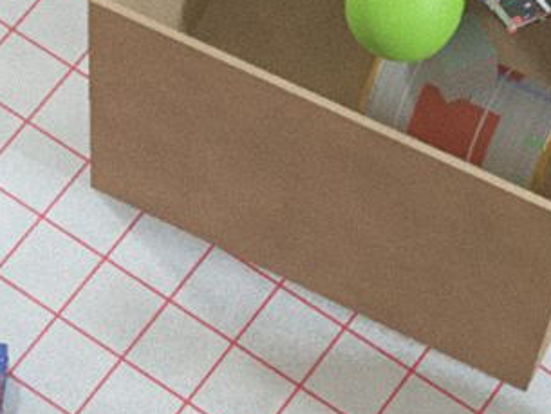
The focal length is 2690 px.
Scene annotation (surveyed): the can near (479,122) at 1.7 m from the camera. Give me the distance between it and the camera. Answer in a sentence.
The camera sees the can near (479,122) at a depth of 1.7 m.
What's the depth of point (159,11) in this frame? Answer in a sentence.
The distance between the lens and point (159,11) is 1.7 m.
